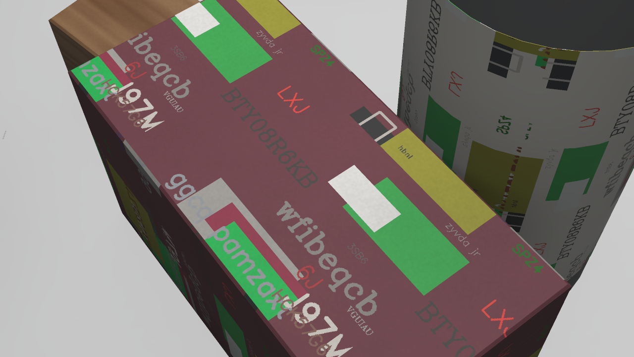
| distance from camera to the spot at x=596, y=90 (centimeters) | 19.2 |
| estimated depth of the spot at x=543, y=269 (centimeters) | 21.2 |
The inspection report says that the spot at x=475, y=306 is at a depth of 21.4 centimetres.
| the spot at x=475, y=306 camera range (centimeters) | 21.4 |
